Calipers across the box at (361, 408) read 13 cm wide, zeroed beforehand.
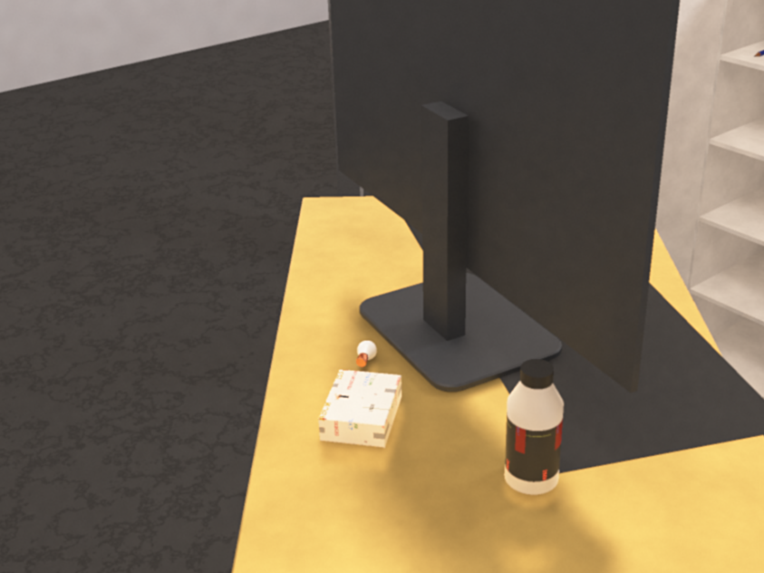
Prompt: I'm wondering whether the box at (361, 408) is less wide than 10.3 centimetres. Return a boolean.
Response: False

